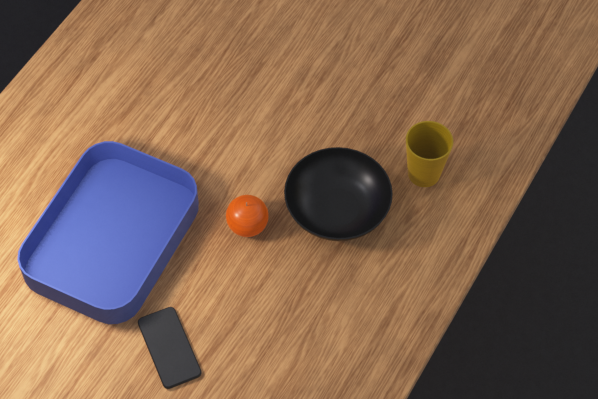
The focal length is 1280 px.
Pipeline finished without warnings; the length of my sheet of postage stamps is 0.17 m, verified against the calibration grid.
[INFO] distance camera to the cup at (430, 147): 2.41 m.
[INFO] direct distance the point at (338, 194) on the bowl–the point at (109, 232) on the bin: 0.43 m.
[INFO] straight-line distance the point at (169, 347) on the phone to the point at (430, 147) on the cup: 0.62 m.
